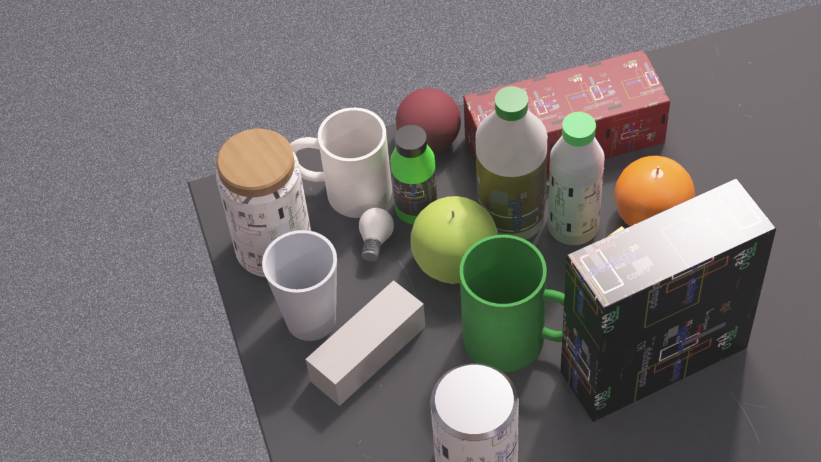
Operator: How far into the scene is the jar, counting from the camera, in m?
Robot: 1.4 m
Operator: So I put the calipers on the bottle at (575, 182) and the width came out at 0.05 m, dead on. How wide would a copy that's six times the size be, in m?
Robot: 0.3 m
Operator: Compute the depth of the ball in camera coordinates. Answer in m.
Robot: 1.57 m
